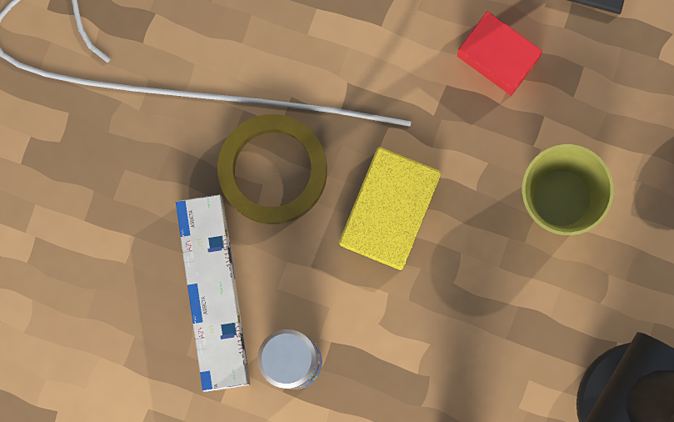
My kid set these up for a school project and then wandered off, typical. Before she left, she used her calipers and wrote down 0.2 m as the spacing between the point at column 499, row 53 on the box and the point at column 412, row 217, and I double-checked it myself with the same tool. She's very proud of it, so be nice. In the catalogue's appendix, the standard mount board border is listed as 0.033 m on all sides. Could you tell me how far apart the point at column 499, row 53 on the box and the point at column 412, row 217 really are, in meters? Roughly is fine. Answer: 0.2
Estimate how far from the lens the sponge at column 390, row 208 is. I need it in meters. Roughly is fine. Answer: 2.1
